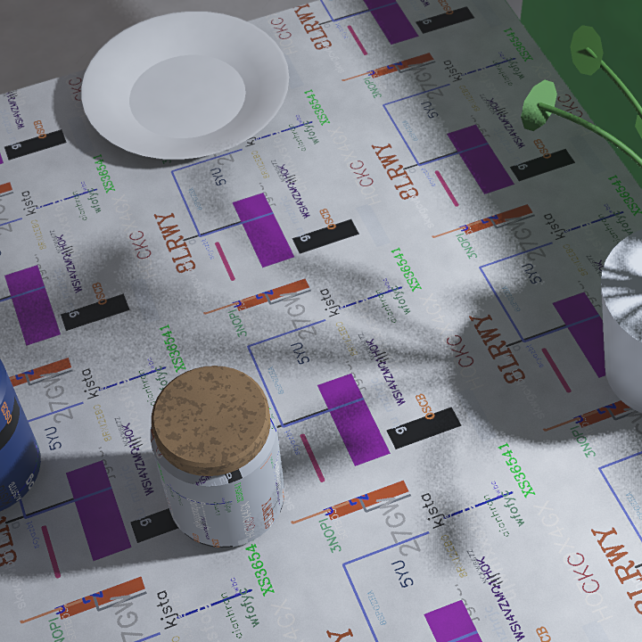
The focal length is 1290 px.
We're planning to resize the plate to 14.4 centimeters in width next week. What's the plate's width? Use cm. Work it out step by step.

Distance ~ 110.9 cm
Opposite edges: (82, 85), (287, 85)
Apparent span = 287 - 82 = 205 px
Physical span = distance * apparent span / focal length = 110.9 * 205 / 1290 = 17.6 cm
